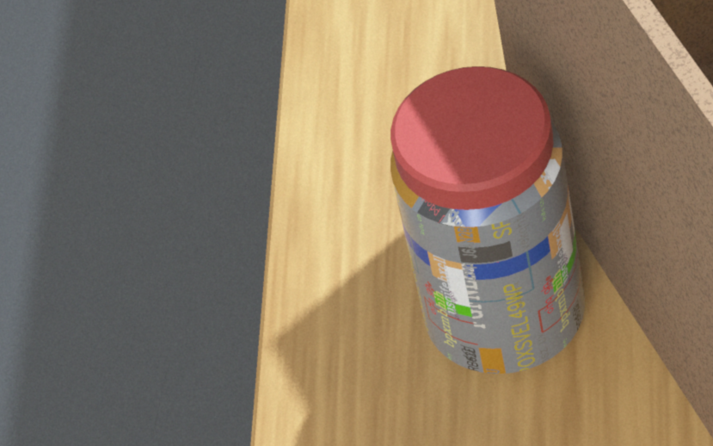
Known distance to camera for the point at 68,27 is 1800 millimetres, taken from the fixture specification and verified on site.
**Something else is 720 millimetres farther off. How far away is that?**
2520 millimetres

